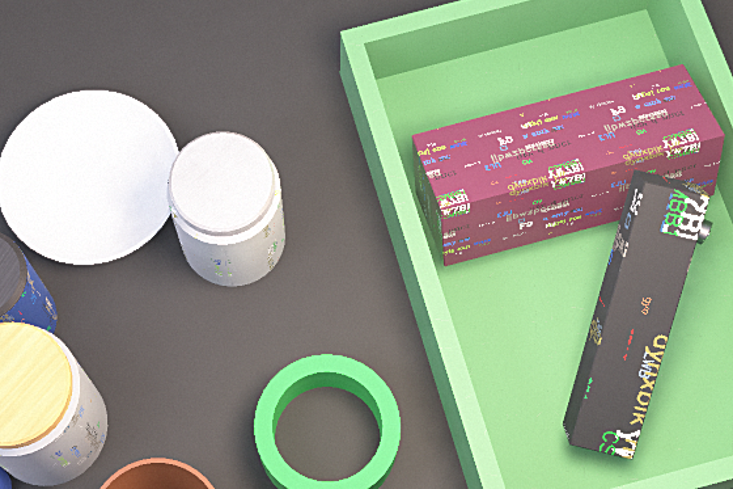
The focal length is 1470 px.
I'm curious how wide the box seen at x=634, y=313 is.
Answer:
Around 0.05 m
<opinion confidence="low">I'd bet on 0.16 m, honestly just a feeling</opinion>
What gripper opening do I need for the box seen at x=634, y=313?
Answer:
Around 0.05 m
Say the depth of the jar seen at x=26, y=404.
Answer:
Around 0.92 m
